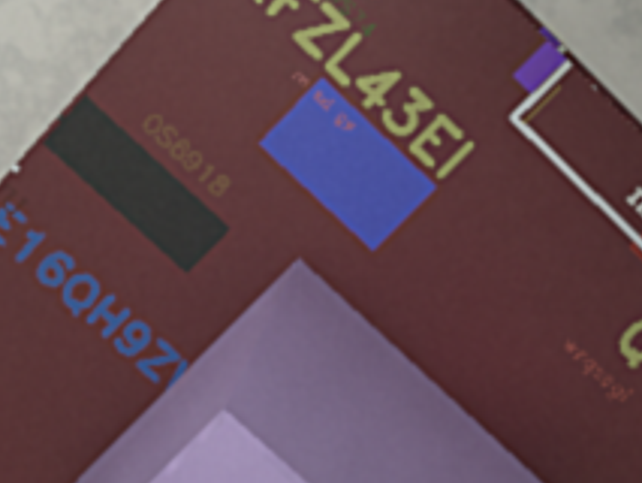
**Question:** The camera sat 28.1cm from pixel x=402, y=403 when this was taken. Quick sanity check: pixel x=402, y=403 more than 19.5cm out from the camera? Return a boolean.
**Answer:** True

